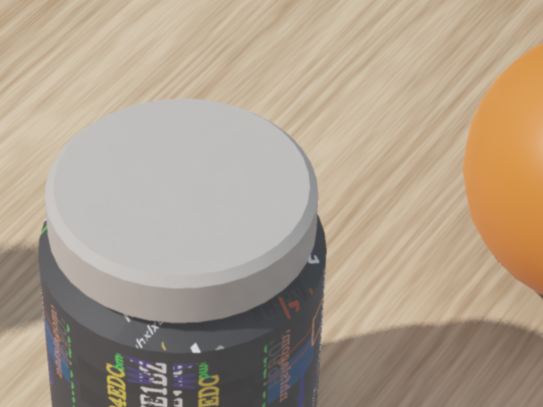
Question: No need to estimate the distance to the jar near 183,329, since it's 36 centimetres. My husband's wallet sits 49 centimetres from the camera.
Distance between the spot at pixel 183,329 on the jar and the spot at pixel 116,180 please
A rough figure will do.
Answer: ~3 centimetres.

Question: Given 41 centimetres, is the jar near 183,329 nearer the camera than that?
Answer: Yes.

